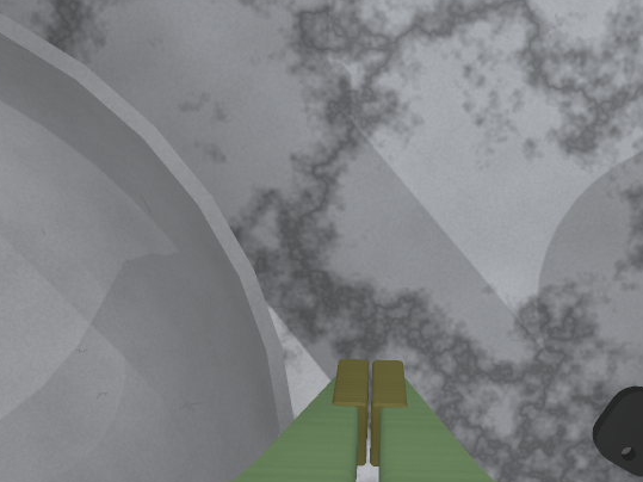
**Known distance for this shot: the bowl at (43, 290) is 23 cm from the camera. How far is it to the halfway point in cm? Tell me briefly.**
It works out to 11.5 cm.

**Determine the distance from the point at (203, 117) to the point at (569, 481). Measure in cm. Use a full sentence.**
A straight line from the point at (203, 117) to the point at (569, 481) would be 18.2 cm long.

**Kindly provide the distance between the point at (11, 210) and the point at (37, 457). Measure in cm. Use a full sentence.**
Taking depth into account, the point at (11, 210) and the point at (37, 457) are 8.8 cm apart.

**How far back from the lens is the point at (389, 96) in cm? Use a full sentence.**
The z-distance from the camera to the point at (389, 96) is 21.3 cm.

